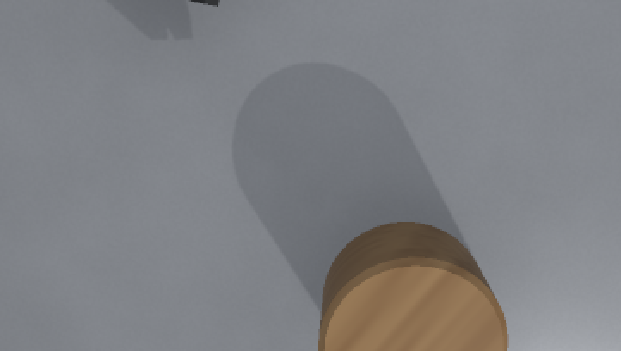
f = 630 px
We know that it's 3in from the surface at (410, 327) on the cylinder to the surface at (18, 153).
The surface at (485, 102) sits 4in from the camera.
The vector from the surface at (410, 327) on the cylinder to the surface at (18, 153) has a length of 3in.
